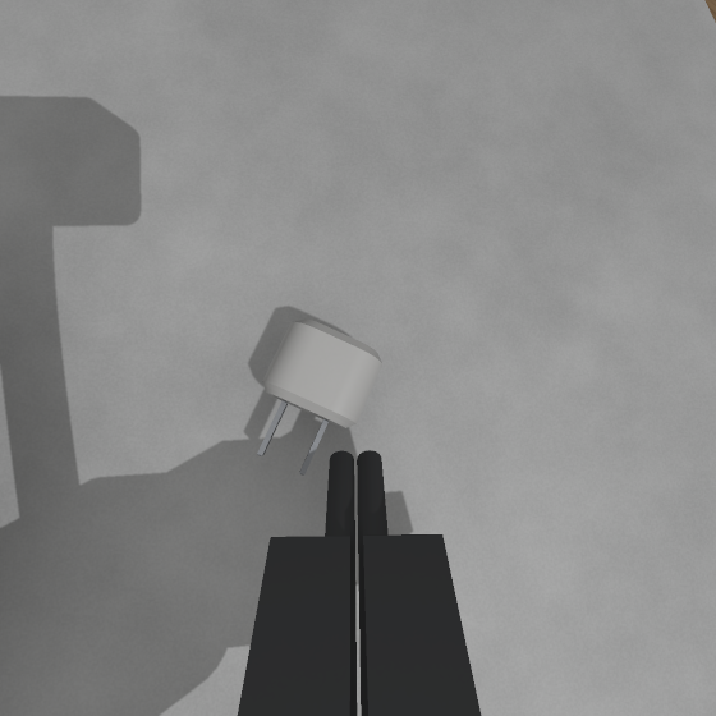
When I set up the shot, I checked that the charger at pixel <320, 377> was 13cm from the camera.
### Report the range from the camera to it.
Along the camera's viewing axis, the charger at pixel <320, 377> is 13cm out.

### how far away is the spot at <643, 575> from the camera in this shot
Seen from the camera, the spot at <643, 575> lies at a depth of 15.2cm.

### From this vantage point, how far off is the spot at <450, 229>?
Measured from the camera, the spot at <450, 229> is 16.3cm away.

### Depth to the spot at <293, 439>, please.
The scene depth at the spot at <293, 439> is 14.7cm.

